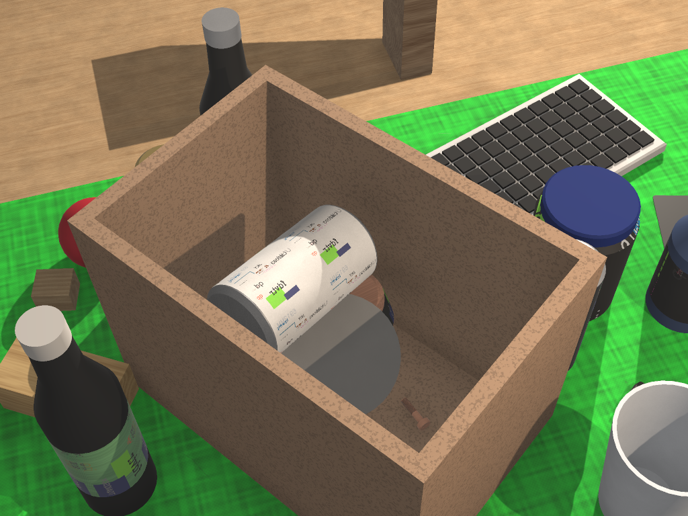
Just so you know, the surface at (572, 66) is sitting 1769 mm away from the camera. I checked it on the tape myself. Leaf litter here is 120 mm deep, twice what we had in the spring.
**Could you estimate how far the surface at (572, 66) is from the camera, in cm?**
I'll go with the given 176.9 centimeters.

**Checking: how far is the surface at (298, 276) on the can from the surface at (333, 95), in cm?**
It comes to 129 centimeters.

